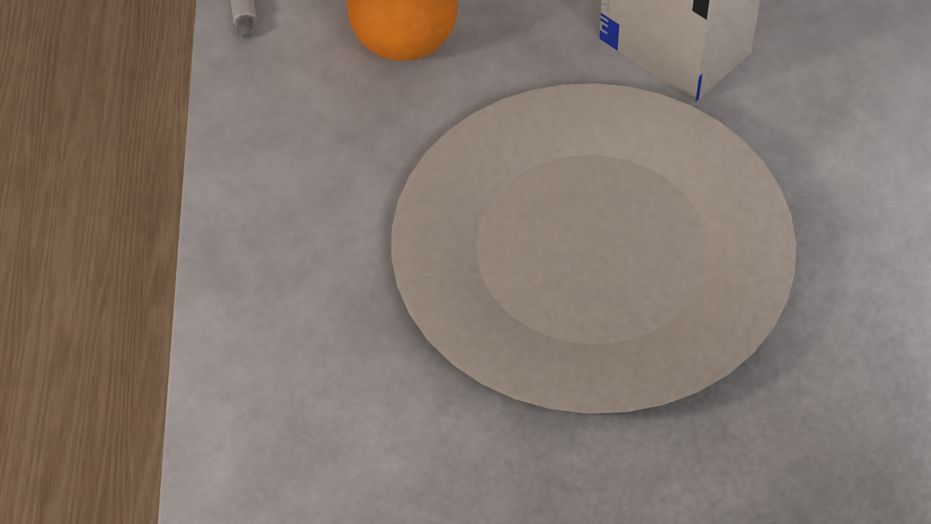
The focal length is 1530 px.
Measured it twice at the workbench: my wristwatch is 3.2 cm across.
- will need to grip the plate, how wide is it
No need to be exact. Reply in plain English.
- Something like 27 cm.
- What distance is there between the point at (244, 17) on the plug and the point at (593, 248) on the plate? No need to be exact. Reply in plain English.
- Estimated: 33 cm.
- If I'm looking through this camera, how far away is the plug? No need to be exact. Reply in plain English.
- 115 cm, roughly.
